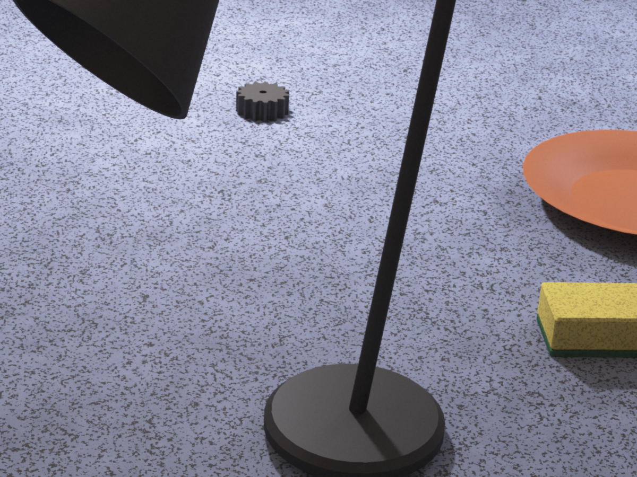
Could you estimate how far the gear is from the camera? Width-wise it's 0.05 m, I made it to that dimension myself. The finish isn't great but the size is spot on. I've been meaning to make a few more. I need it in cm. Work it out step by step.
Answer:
Actual span = 5.0 cm (from the question)
Edge pixels: (236, 102), (289, 102)
Apparent span = 289 - 236 = 53 px
Focal length ≈ 1430 px
Depth = focal length * actual span / apparent span = 1430 * 5.0 / 53 = 134.9 cm
